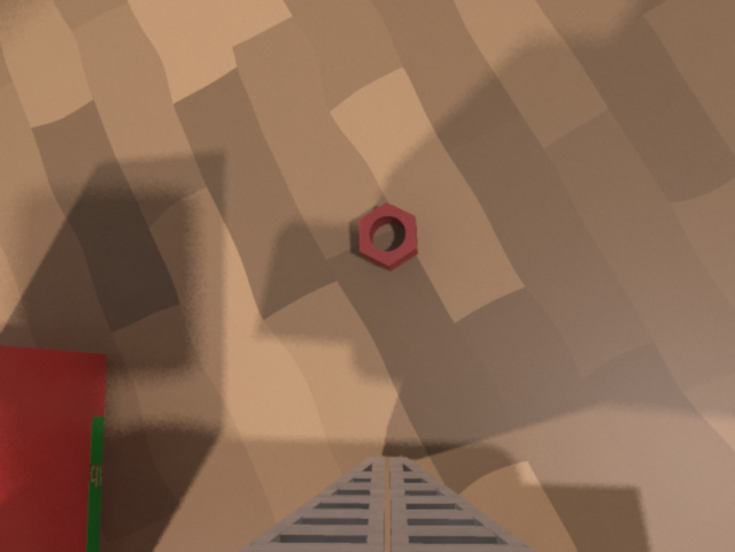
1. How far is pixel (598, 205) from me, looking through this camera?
13.4 cm.
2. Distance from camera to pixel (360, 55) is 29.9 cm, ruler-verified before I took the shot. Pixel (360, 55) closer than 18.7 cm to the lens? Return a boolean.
False
